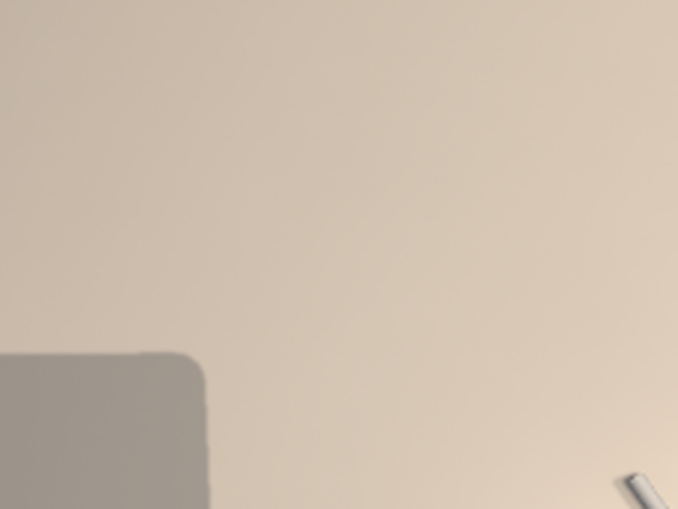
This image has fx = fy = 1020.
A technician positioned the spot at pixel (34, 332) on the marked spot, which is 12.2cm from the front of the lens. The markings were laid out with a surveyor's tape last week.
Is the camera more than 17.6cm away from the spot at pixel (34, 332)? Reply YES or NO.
NO
